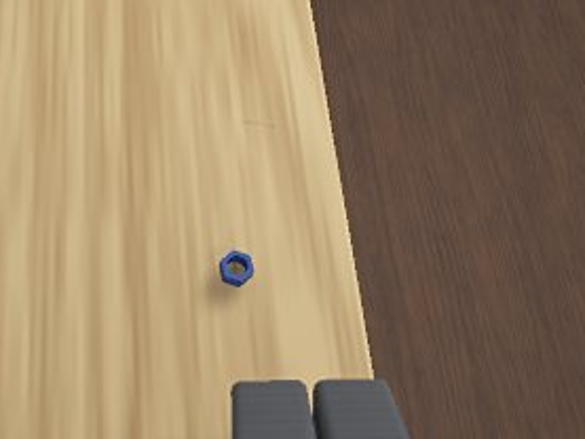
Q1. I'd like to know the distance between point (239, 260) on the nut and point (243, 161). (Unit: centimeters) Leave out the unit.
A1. 3.8

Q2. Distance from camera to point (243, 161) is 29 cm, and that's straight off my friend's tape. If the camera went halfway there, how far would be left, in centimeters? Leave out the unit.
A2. 14.5

